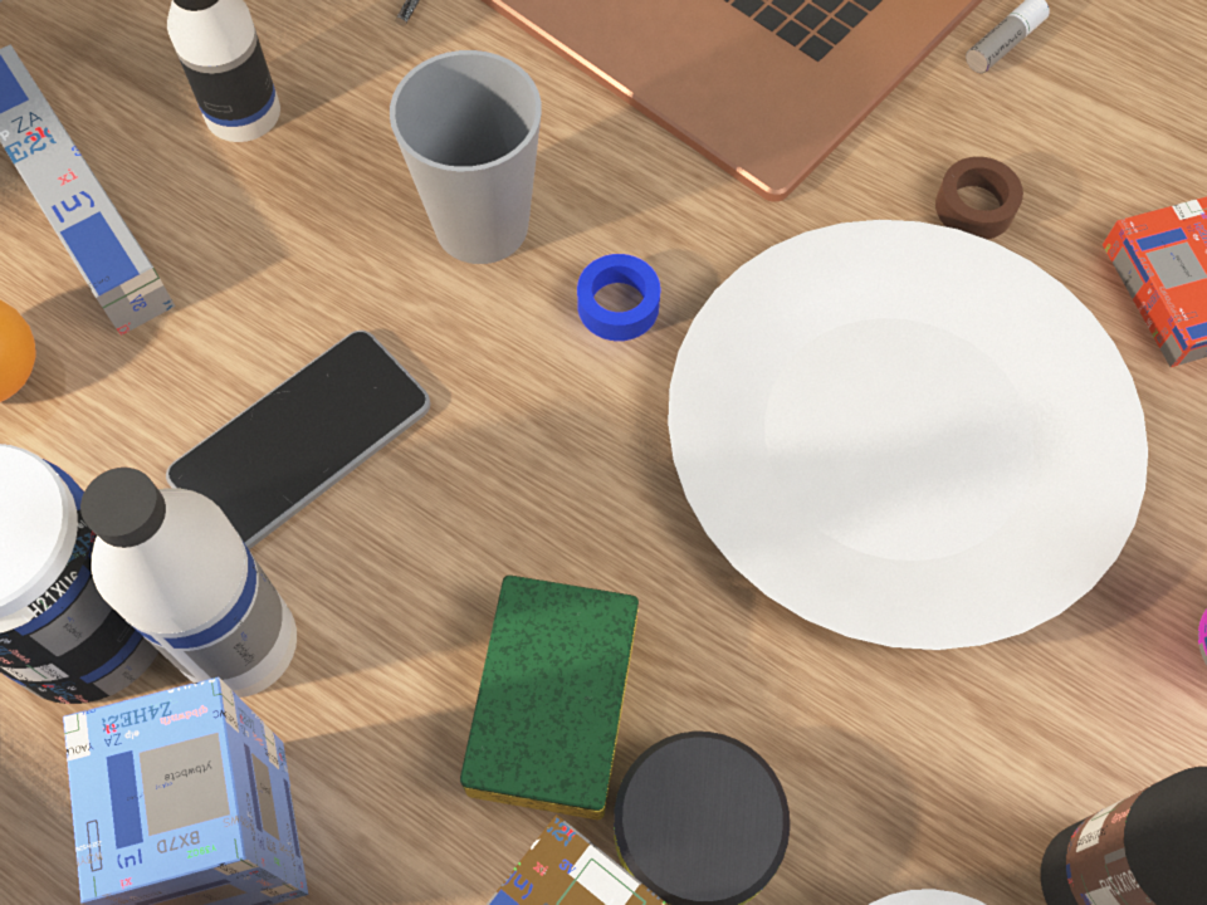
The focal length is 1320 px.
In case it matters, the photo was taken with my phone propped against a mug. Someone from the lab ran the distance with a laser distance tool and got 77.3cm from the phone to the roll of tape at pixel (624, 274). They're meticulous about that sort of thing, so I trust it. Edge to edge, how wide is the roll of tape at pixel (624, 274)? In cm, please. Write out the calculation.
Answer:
Depth = 77.3 cm (as stated)
Edges: (577, 297), (659, 297)
Apparent span = 659 - 577 = 82 px
Real span = depth * apparent span / focal length = 77.3 * 82 / 1320 = 4.8 cm
